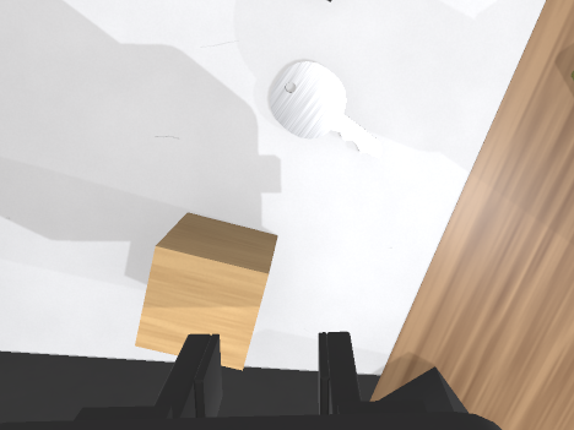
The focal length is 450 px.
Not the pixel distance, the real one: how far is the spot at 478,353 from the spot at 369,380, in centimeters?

Close to 59.8 centimeters.

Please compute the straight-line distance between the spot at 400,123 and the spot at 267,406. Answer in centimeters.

I get 61.3 centimeters.

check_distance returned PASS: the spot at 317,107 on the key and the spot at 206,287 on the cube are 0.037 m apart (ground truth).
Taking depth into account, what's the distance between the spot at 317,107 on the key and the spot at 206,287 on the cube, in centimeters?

Straight line: 3.7 centimeters.

